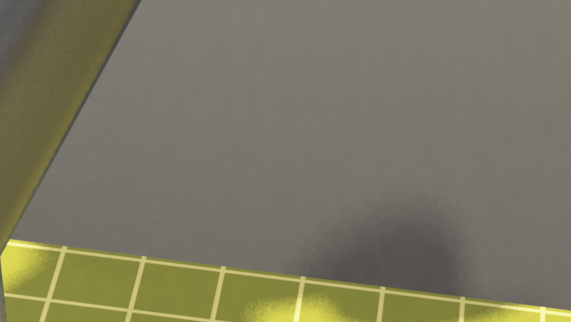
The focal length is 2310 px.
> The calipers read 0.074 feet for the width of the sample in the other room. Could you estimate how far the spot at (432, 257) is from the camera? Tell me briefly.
Close to 5 feet.
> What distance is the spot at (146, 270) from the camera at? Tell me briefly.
Approximately 4.3 feet.
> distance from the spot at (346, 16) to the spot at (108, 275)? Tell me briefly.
Estimated: 0.8 feet.
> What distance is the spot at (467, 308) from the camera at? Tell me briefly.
Estimated at 4.2 feet.
